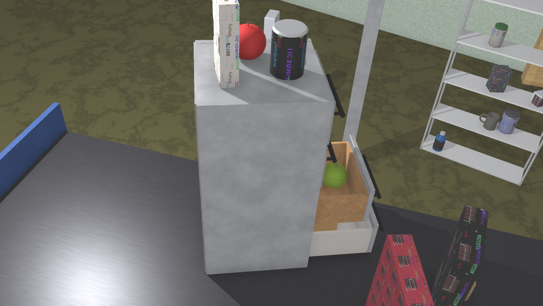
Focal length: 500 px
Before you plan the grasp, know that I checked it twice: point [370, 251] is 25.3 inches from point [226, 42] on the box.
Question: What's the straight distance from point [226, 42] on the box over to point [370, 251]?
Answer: 25.3 inches

